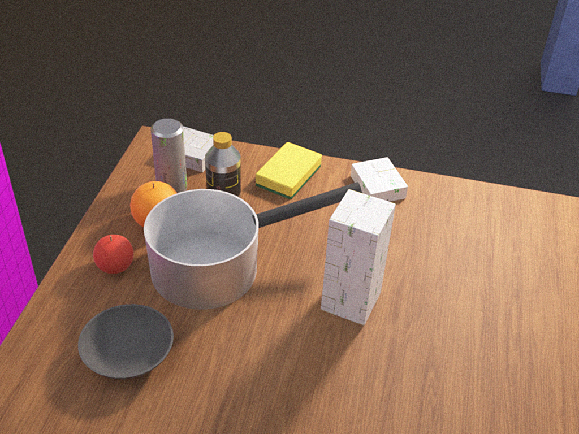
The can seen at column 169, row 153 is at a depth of 128 cm.
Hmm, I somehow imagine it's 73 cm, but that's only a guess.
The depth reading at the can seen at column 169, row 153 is 128 cm.
